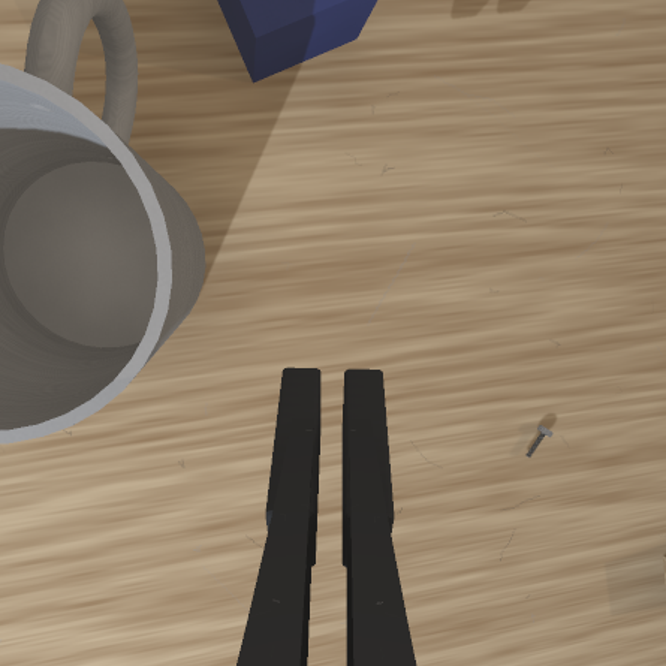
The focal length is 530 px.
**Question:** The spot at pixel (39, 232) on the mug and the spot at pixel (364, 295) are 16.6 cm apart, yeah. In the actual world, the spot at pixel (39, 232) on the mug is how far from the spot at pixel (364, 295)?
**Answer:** 16.6 cm

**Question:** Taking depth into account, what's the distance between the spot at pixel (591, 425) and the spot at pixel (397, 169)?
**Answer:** 19.9 cm

